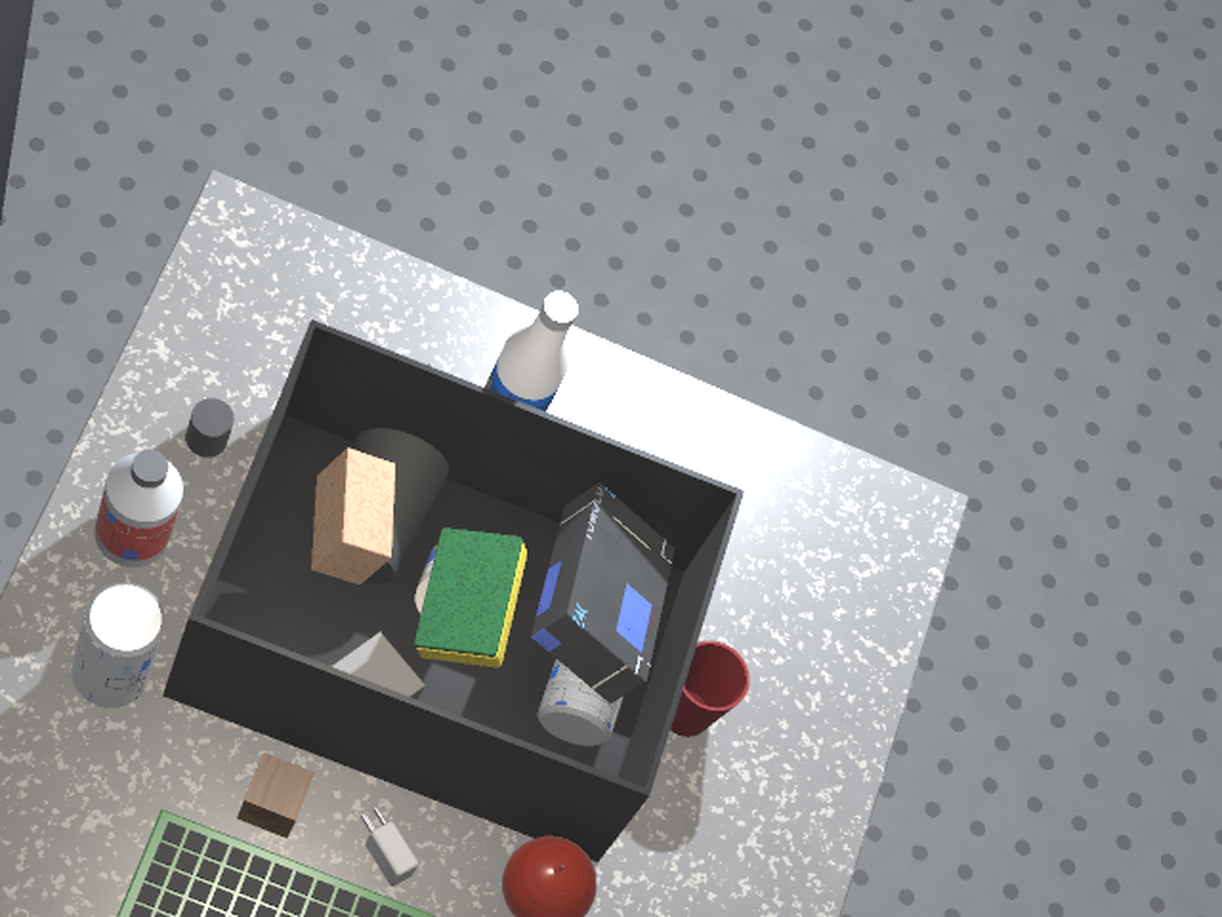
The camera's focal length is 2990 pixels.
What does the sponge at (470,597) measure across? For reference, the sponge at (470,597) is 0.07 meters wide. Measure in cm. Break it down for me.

Real span ≈ 7.0 cm (your figure)
So the width is 7.0 cm.
